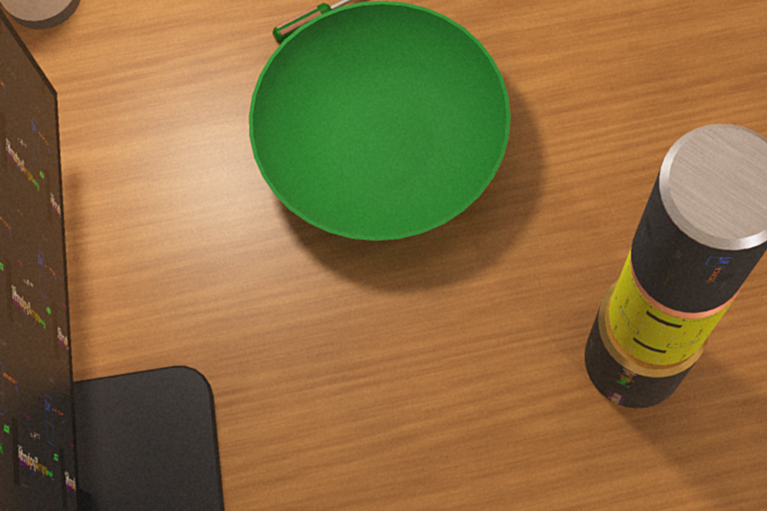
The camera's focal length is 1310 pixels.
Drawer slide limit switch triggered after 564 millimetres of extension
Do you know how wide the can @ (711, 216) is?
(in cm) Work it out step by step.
Depth ≈ 64.0 cm
Opposite edges: (653, 186), (765, 250)
Span in the image = sqrt((765 - 653)^2 + (250 - 186)^2) = 129 px
Real span = depth * span in the image / focal length = 64.0 * 129 / 1310 = 6.3 cm
